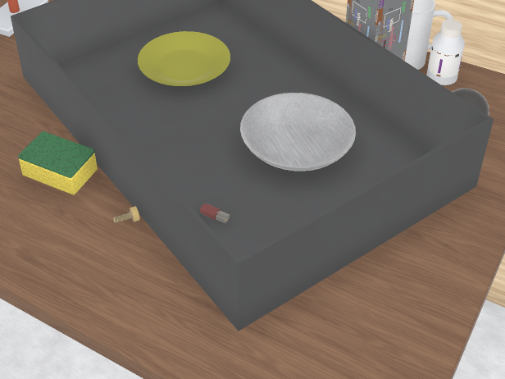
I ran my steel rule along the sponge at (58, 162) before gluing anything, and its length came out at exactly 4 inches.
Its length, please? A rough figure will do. 4 inches.
